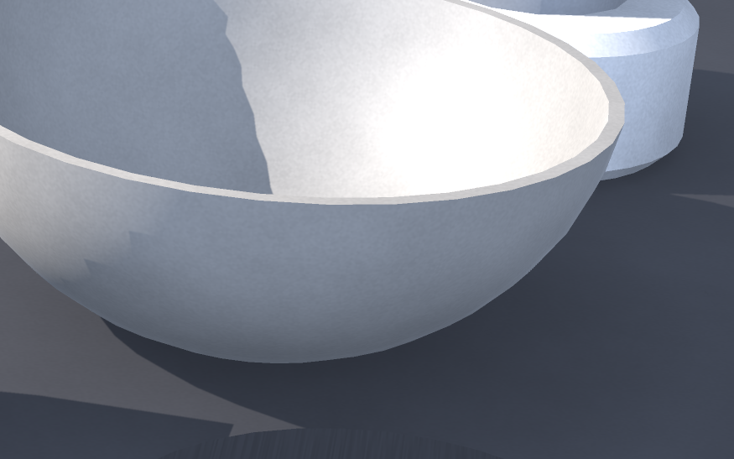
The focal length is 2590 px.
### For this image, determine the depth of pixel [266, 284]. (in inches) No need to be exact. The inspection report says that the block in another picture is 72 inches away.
17 inches

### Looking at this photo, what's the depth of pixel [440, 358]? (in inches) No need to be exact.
19 inches

